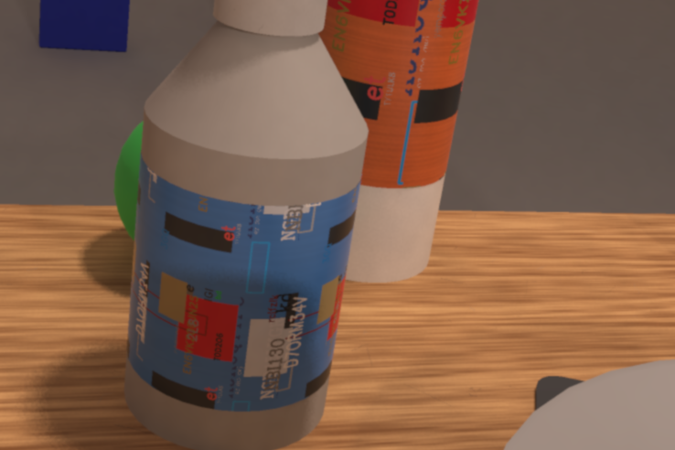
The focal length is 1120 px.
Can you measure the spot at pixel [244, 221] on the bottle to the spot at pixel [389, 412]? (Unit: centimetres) About 9.5 centimeters apart.
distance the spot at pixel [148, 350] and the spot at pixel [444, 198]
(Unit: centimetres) I get 195.2 centimeters.
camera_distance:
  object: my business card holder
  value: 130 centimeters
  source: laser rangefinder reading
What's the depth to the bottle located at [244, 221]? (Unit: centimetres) It's 29.2 centimeters away.
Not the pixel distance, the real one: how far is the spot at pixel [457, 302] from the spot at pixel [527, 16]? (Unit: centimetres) The distance is about 352.2 centimeters.
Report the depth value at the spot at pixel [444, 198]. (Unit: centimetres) Depth: 225 centimeters.
